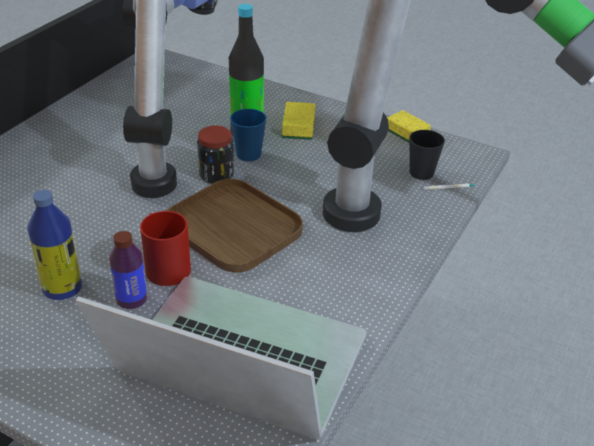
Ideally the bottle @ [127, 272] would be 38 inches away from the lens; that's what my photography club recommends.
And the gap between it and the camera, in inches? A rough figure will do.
Roughly 51 inches from the viewpoint.
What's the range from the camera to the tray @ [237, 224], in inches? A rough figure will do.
Close to 60 inches.
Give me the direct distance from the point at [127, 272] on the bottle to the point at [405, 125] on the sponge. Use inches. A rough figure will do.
Roughly 31 inches.
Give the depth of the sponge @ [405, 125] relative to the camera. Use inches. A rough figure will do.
I'd estimate 70 inches.
